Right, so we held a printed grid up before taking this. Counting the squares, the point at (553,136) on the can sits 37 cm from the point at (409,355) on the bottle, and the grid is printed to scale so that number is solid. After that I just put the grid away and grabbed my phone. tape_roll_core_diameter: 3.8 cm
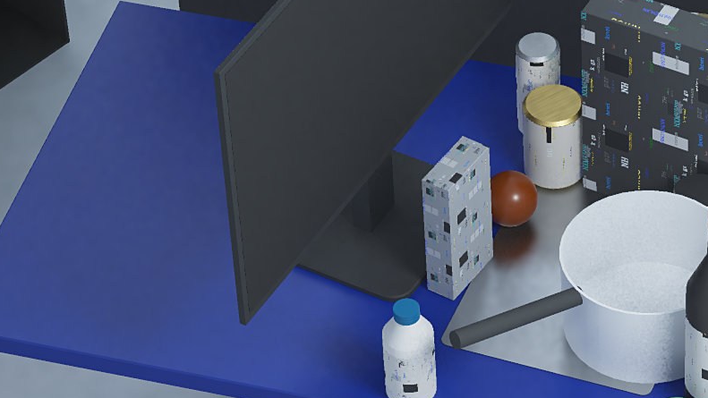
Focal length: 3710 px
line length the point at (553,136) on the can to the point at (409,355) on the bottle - 37 cm
